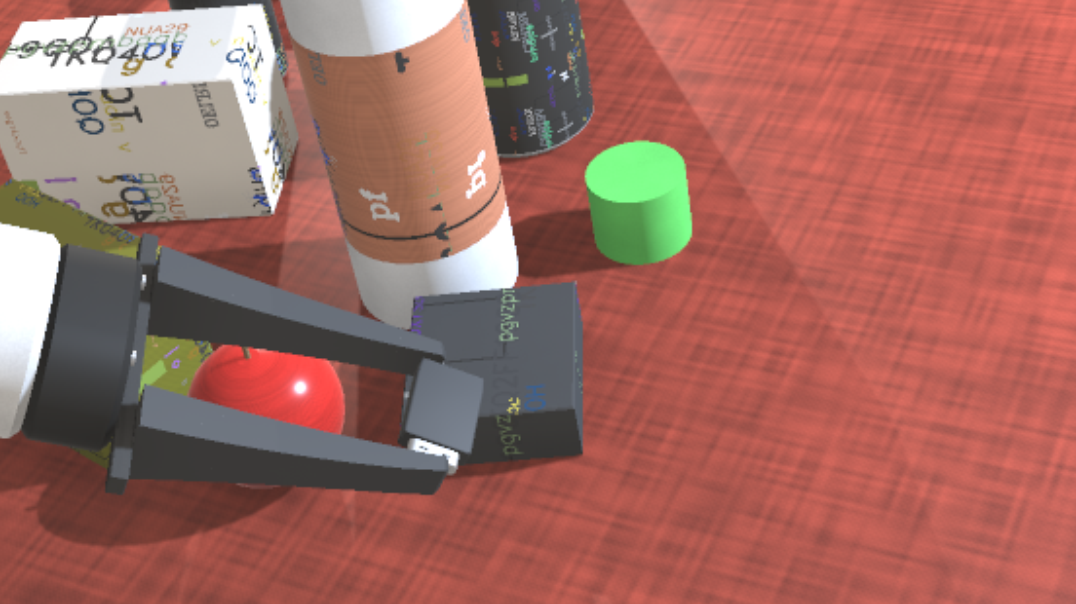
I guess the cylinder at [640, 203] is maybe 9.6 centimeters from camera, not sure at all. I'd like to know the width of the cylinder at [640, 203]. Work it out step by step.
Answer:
Distance ≈ 83.2 cm
Edges: (591, 208), (687, 197)
Size in pixels = √((687 - 591)² + (208 - 197)²) = 97 px
Focal length ≈ 1820 px
Actual size = distance · size in pixels / focal length = 83.2 · 97 / 1820 = 4.4 cm
